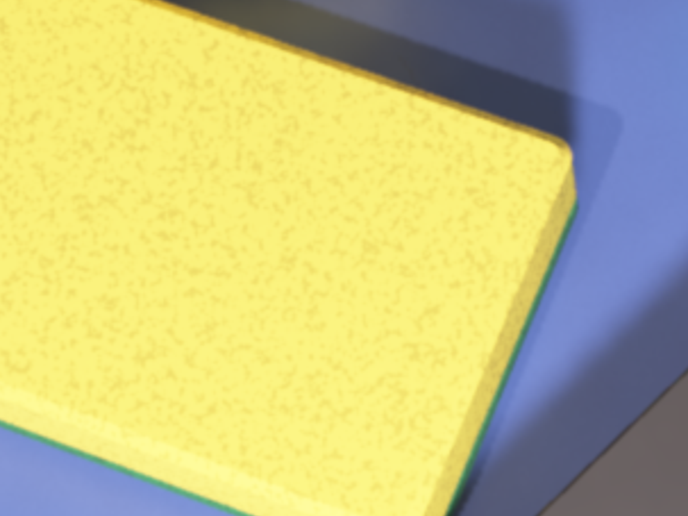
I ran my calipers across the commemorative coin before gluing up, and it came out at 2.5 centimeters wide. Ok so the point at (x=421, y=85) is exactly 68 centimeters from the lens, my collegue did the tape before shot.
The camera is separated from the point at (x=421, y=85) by 68 centimeters.
